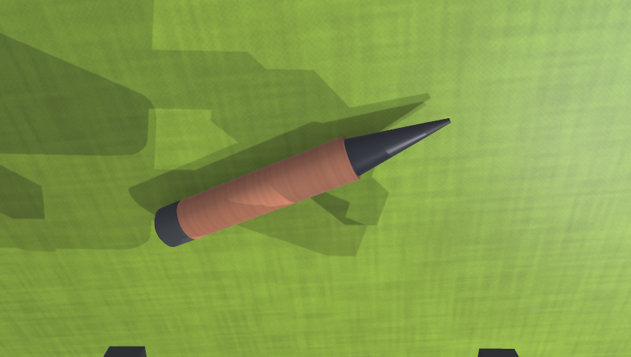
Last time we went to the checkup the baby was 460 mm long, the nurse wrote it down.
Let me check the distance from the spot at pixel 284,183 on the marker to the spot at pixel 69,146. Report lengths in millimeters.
63
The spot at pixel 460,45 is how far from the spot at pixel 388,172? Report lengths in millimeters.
40
